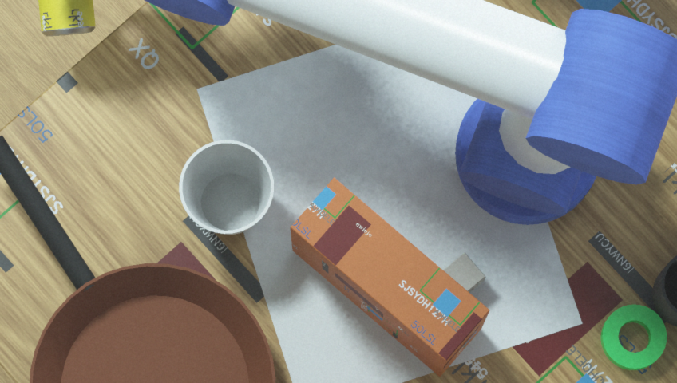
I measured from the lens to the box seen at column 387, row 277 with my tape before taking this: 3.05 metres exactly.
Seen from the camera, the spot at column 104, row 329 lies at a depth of 3.22 metres.
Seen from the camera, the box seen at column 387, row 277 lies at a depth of 3.05 metres.
